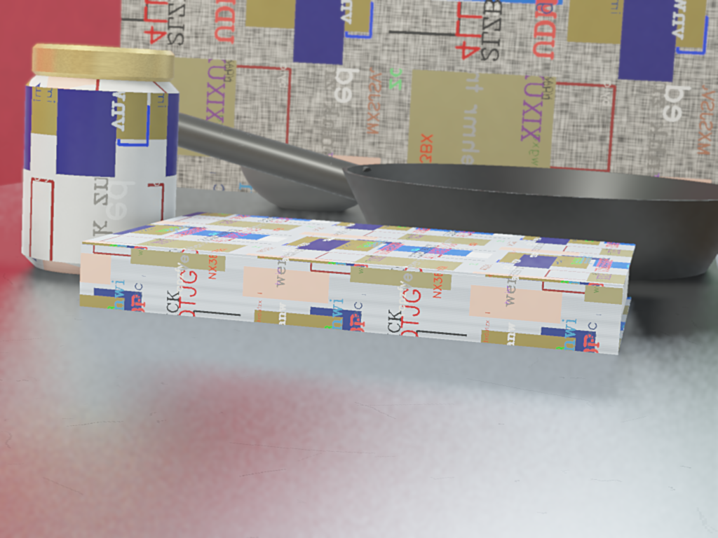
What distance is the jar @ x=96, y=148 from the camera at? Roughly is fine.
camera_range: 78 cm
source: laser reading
78 cm
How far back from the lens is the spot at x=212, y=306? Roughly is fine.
68 cm
